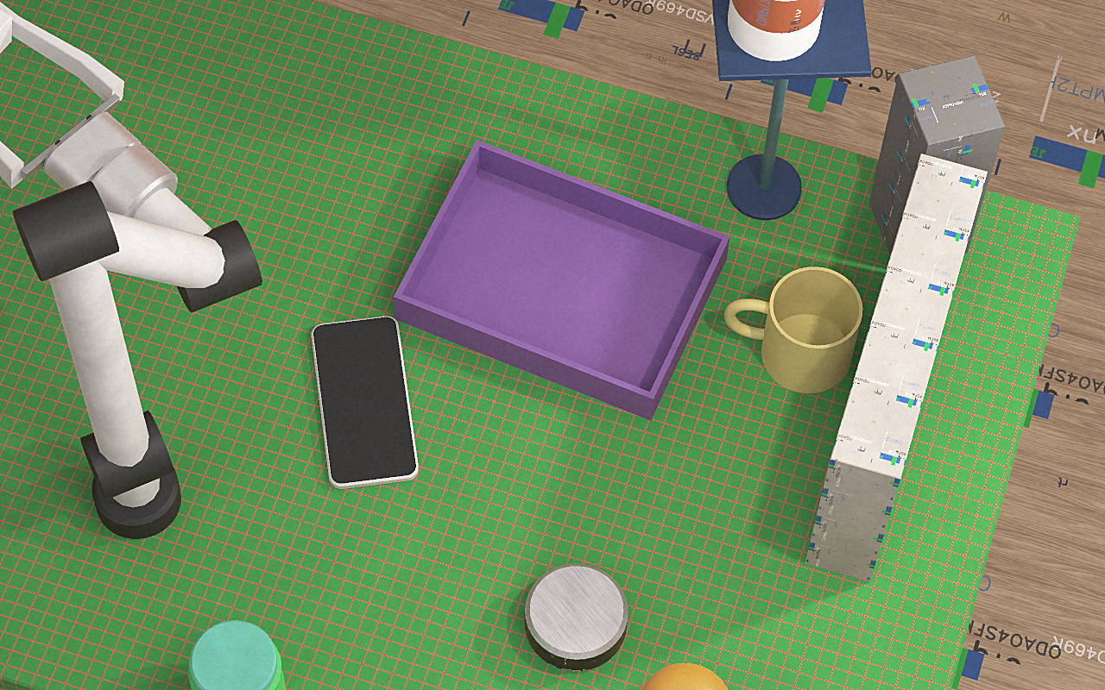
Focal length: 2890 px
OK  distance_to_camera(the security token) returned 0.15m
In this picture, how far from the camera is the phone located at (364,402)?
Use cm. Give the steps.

Physical size ≈ 7.6 cm
Edges: (320, 407), (408, 396)
Apparent size = sqrt((408 - 320)^2 + (407 - 396)^2) = 89 px
Depth = focal length * physical size / apparent size = 2890 * 7.6 / 89 = 246.8 cm
